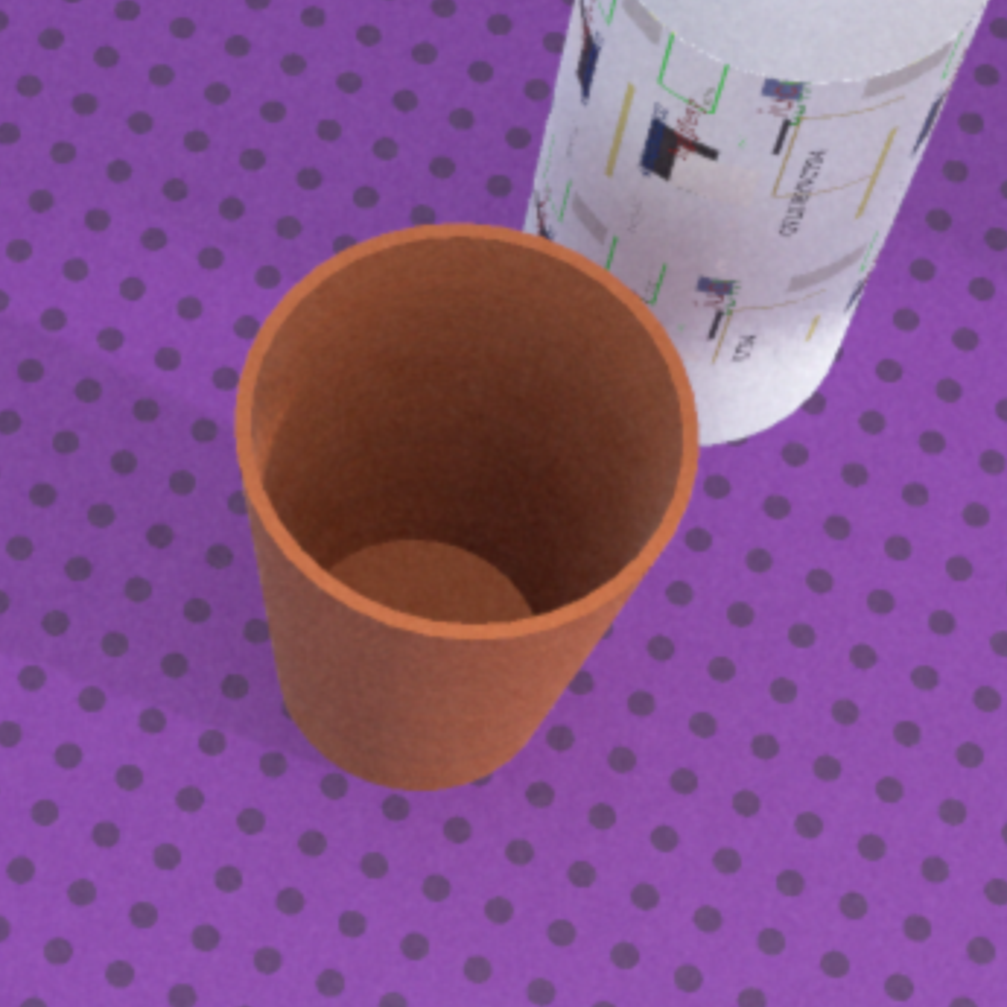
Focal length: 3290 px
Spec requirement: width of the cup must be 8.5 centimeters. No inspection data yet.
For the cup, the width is 8.4 centimeters.
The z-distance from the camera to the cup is 70.9 centimeters.
